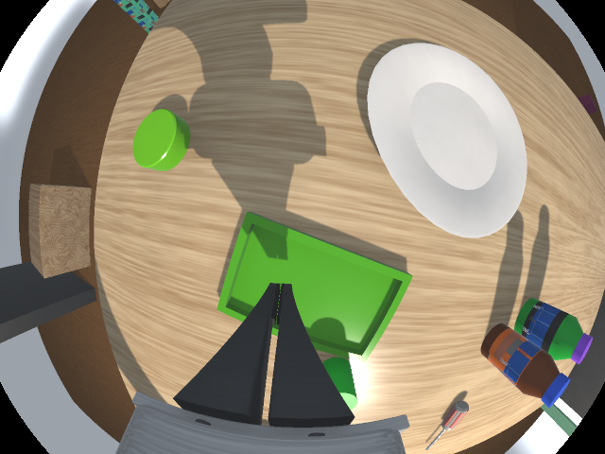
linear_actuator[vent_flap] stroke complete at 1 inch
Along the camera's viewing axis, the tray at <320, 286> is 6 inches out.
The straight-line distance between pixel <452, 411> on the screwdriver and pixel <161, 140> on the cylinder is 17 inches.
